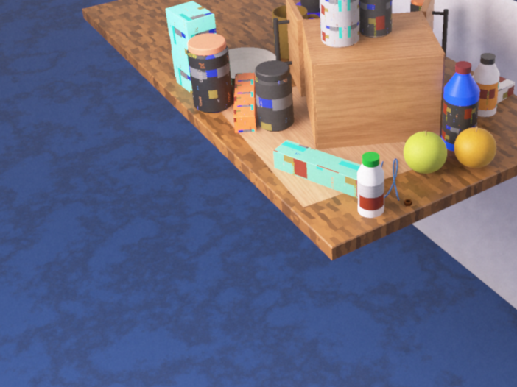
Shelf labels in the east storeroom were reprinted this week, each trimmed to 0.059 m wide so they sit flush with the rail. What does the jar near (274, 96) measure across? Approx. 0.07 m.
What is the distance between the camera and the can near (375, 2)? Approx. 1.54 m.
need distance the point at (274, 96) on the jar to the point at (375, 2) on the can Approx. 0.27 m.
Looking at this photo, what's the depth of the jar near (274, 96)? Approx. 1.6 m.
